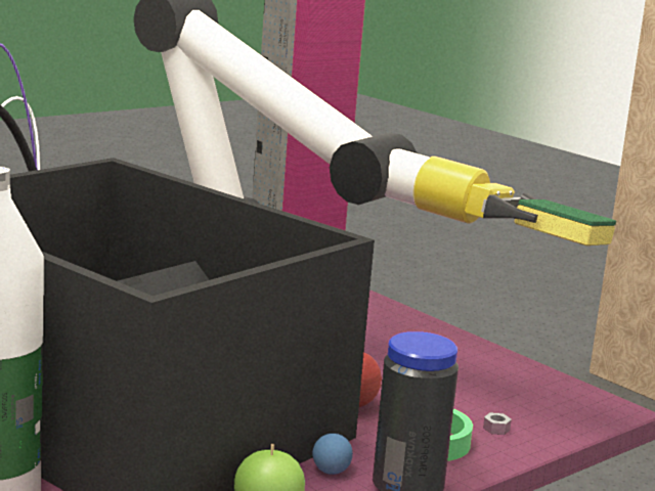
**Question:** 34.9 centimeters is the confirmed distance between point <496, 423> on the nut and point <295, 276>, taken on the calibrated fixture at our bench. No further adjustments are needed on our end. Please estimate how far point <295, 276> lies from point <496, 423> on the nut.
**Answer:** 34.9 centimeters

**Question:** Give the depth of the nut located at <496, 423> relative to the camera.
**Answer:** 148.5 centimeters

